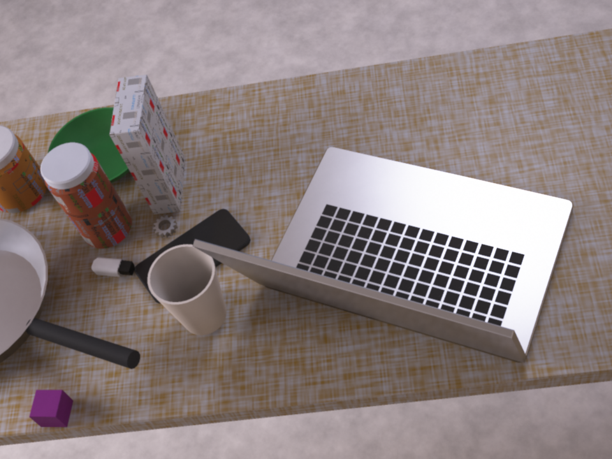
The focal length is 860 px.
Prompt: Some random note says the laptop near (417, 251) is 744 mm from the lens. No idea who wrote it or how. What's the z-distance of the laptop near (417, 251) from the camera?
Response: 1069 mm

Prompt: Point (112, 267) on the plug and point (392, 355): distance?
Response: 388 mm

